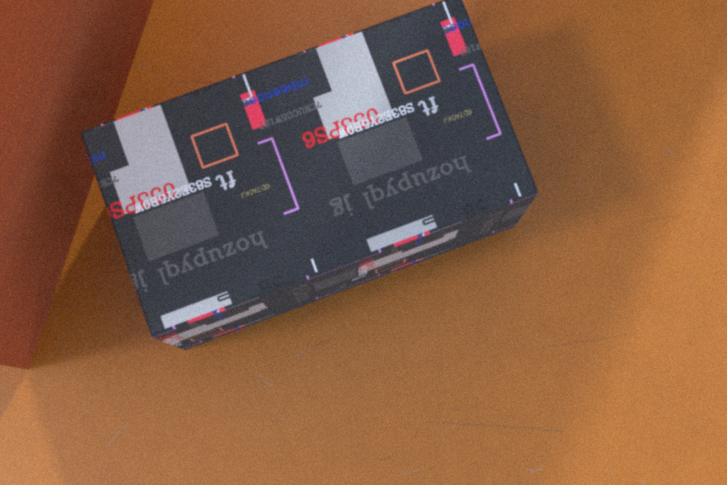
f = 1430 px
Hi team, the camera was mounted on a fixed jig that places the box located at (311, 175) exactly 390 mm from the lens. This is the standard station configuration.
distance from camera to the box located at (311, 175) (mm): 390
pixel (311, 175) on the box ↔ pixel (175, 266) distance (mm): 44
